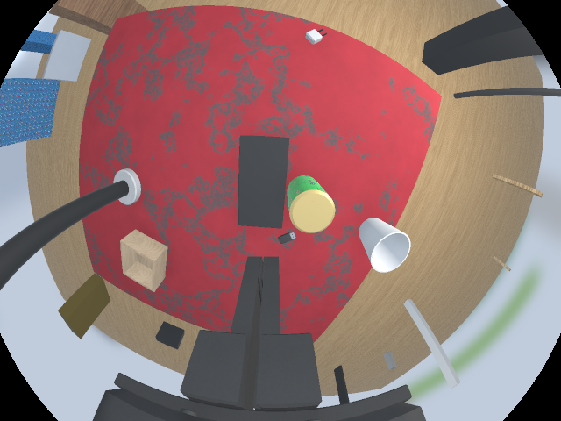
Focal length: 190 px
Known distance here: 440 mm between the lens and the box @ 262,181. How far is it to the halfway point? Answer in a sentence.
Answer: That comes to 220 mm.
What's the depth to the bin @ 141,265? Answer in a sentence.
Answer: The bin @ 141,265 sits 560 mm from the camera.
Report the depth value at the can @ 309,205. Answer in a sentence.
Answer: The range from the camera to the can @ 309,205 is 327 mm.
